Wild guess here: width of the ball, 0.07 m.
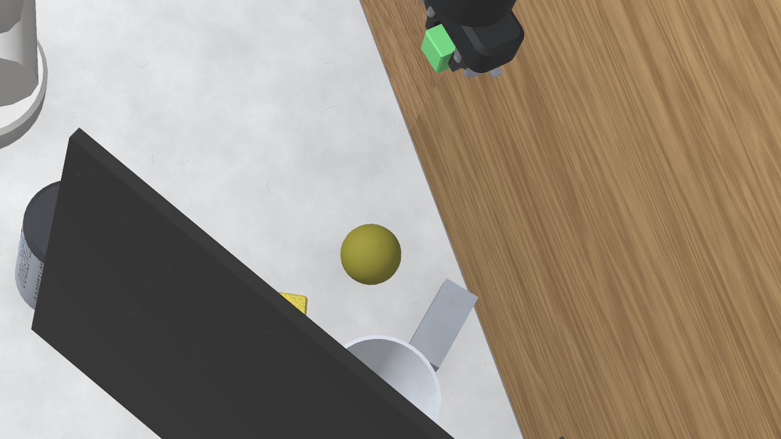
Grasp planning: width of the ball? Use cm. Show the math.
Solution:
Distance ≈ 151.1 cm
Endpoints: (340, 254), (401, 254)
Span in the image = 401 - 340 = 61 px
Focal length ≈ 1900 px
True span = distance * span in the image / focal length = 151.1 * 61 / 1900 = 4.9 cm
